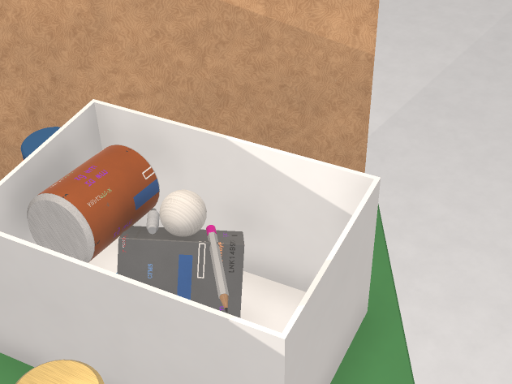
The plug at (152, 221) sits 0.762 metres from the camera.
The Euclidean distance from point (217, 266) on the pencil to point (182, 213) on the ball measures 0.06 metres.
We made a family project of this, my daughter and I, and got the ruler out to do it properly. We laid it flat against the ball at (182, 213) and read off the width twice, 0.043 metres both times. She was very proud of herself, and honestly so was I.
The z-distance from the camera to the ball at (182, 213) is 0.765 metres.
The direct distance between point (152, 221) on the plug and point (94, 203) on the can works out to 0.068 metres.
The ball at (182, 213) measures 0.043 metres across.
